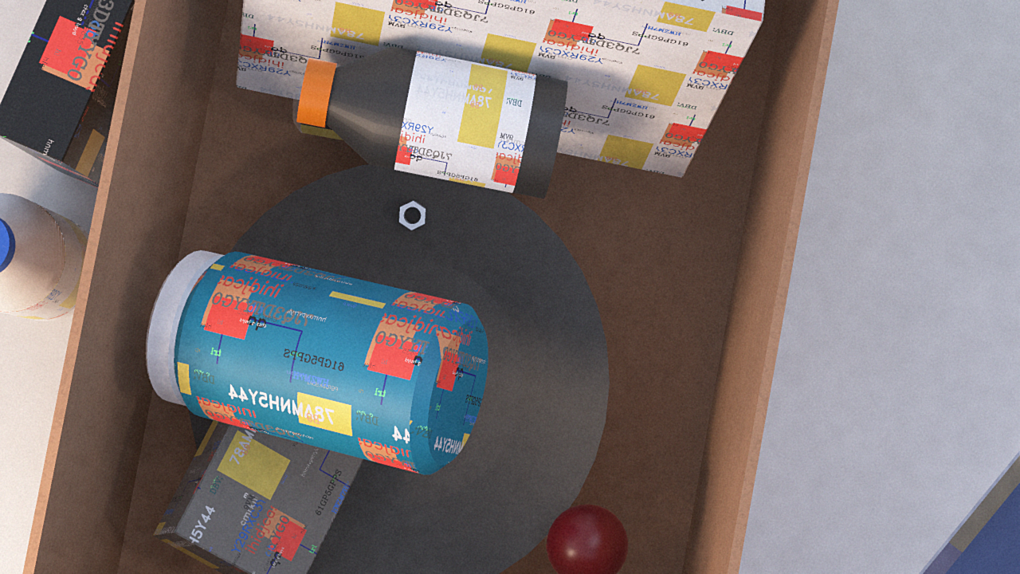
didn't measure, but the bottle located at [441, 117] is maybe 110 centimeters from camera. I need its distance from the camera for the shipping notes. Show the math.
Actual size ≈ 5.5 cm
Edges: (418, 174), (441, 56)
Size in pixels = √((441 − 418)² + (174 − 56)²) = 120 px
Focal length ≈ 2210 px
Depth = focal length × actual size / size in pixels = 2210 × 5.5 / 120 = 101.3 cm
